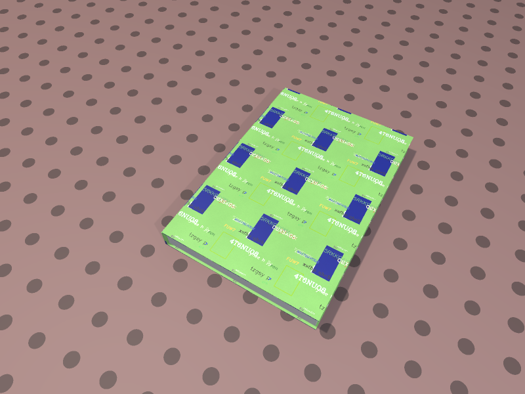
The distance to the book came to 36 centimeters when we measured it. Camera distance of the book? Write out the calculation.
Depth = 36.0 cm (your figure)
No estimate is needed, so the answer is 36.0 cm.
